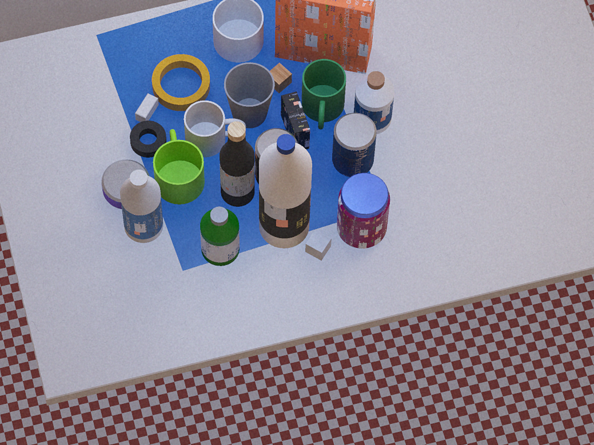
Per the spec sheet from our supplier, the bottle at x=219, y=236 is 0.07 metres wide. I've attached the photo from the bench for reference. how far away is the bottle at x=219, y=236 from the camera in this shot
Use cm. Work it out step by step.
True size ≈ 7.0 cm, as given
Edge pixels: (200, 236), (239, 236)
Apparent size = 239 − 200 = 39 px
Focal length ≈ 2280 px
Distance = focal length × true size ÷ apparent size = 2280 × 7.0 ÷ 39 = 409.2 cm
